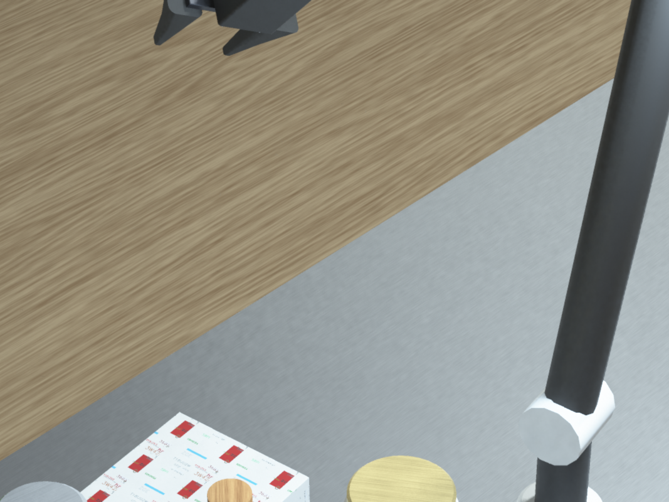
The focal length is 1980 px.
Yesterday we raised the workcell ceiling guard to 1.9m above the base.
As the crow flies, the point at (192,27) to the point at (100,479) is 2.5m.
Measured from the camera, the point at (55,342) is 3.2m away.
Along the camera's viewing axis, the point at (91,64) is 3.9m out.
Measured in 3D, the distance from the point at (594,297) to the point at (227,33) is 2.6m.
